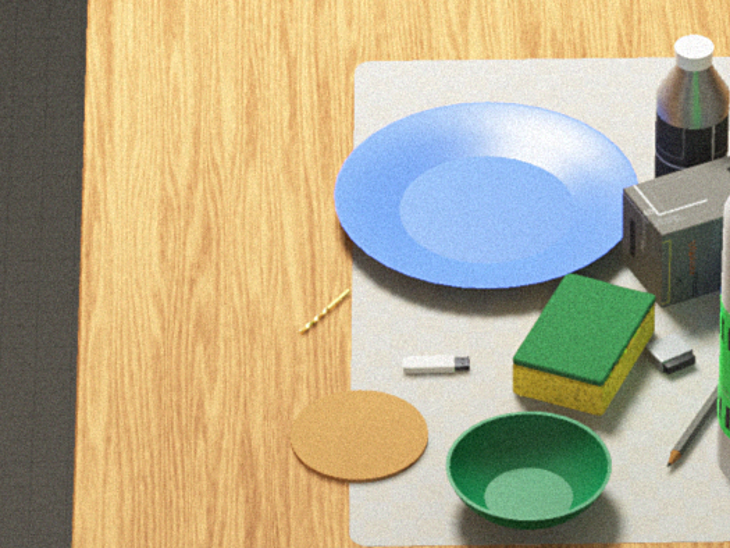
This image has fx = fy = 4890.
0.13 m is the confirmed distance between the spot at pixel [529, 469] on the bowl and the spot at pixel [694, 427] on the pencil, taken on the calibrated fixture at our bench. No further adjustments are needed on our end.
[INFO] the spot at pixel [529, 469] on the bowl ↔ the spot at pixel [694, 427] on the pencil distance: 0.13 m
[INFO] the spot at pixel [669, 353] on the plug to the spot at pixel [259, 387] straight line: 0.31 m
